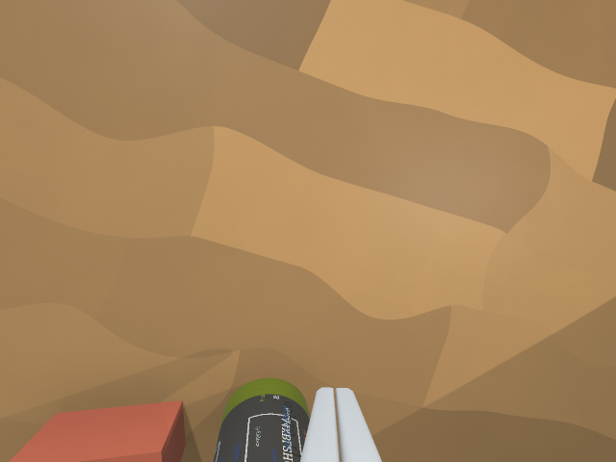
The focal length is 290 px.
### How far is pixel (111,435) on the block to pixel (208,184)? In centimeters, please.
14

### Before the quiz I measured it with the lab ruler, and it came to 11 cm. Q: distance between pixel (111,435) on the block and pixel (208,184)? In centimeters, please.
11

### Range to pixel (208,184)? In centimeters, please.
12.6

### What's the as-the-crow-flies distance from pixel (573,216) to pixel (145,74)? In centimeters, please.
21.7

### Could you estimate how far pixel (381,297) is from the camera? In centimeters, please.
14.4

